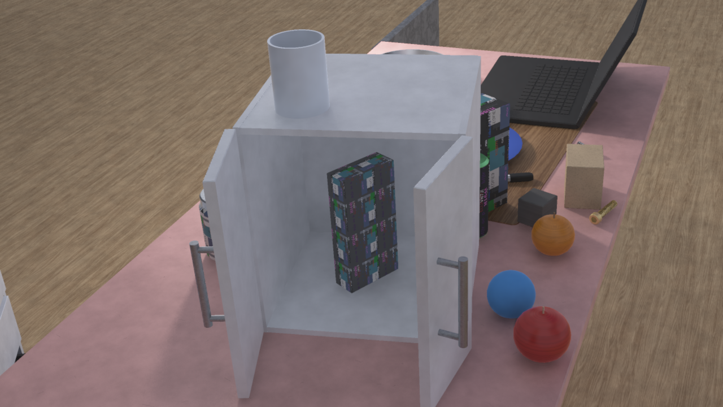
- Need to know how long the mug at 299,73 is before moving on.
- 0.114 m
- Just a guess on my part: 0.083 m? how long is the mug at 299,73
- 0.114 m
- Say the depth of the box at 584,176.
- 1.445 m
